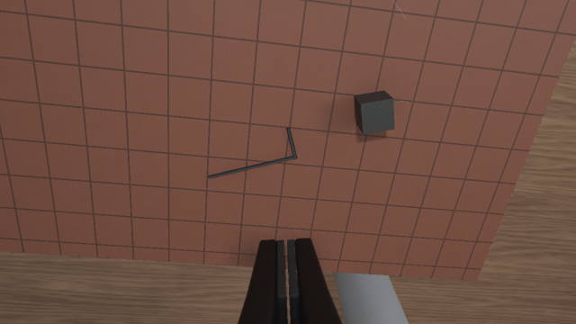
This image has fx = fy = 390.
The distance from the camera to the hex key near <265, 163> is 36 centimeters.
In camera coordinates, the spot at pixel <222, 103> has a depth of 34 centimeters.
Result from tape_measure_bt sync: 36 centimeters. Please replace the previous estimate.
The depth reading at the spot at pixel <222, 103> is 36 centimeters.
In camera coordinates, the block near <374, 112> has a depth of 34 centimeters.
